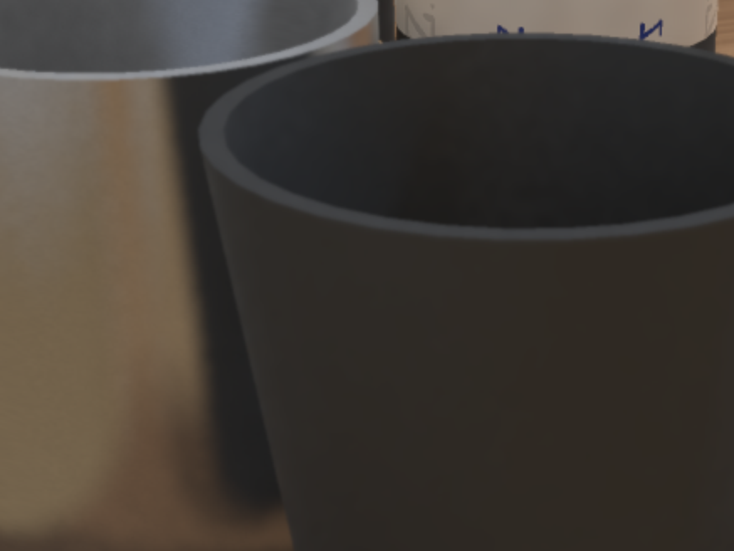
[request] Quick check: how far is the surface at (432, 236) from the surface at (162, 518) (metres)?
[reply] 0.101m
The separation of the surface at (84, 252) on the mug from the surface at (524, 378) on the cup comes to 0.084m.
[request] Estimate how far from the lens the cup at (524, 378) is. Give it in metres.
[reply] It's 0.197m away.
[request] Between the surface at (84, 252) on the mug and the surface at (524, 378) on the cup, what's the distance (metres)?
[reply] Straight line: 0.084m.
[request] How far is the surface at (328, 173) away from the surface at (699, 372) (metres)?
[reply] It comes to 0.071m.
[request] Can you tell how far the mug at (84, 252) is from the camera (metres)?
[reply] It's 0.258m away.
